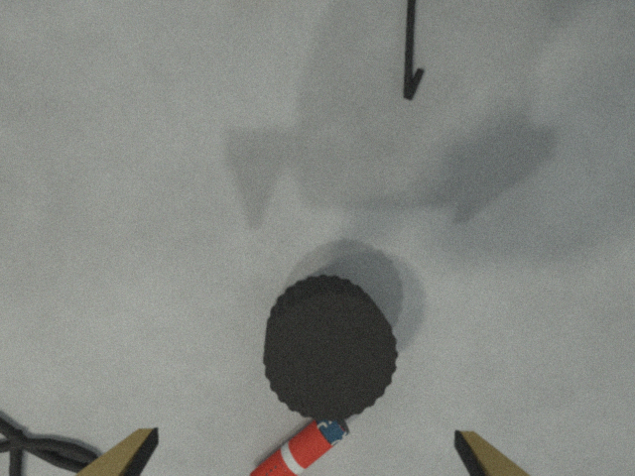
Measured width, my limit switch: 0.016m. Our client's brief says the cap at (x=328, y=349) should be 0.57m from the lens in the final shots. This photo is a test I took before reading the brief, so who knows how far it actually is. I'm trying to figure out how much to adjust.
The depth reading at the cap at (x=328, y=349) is 0.17m.
